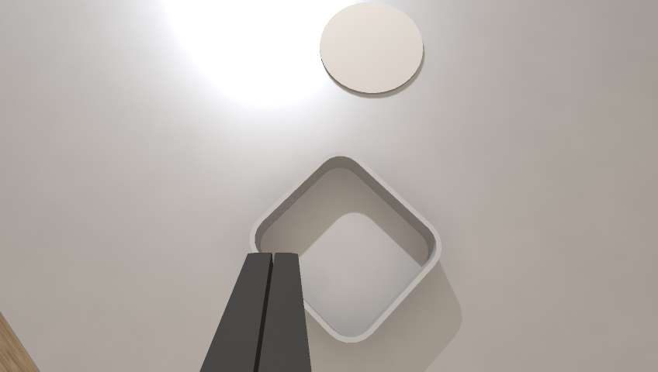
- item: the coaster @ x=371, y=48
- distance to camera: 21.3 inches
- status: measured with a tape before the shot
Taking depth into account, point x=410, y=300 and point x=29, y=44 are 21.1 inches apart.
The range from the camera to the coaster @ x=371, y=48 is 21.3 inches.
